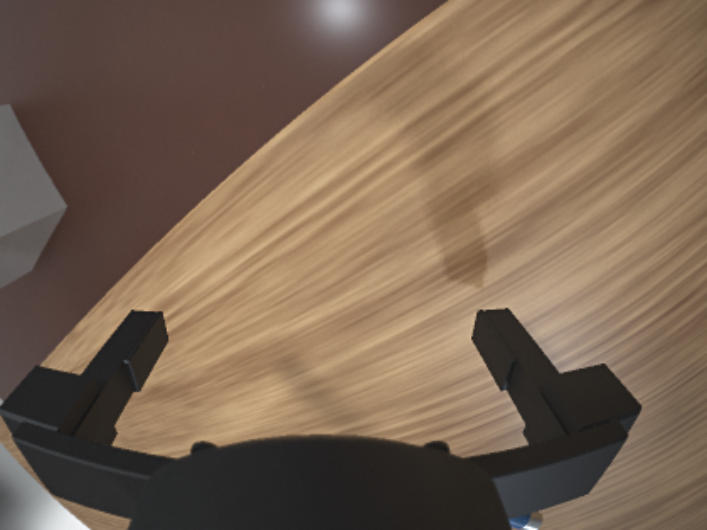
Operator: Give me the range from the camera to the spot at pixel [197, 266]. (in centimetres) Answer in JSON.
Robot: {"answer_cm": 15.1}
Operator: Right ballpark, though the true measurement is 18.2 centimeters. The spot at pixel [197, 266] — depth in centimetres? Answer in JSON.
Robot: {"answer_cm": 18.2}
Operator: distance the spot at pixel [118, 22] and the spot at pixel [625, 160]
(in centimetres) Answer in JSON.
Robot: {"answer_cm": 162.3}
